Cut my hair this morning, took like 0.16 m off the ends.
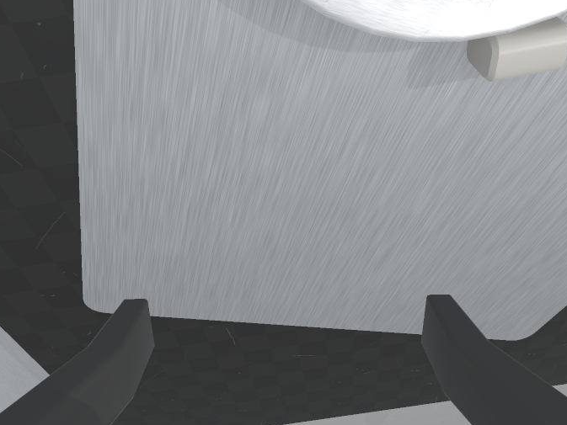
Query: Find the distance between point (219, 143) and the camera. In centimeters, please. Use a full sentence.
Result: The distance between the lens and point (219, 143) is 26.5 centimetres.
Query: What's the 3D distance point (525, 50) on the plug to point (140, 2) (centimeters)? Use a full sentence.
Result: In the real scene, point (525, 50) on the plug and point (140, 2) are separated by 18.1 centimetres, point to point.
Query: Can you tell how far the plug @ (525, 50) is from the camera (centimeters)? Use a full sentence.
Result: In camera coordinates, the plug @ (525, 50) has a depth of 20.9 centimetres.
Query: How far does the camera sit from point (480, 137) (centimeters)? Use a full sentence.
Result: In camera coordinates, point (480, 137) has a depth of 28.2 centimetres.
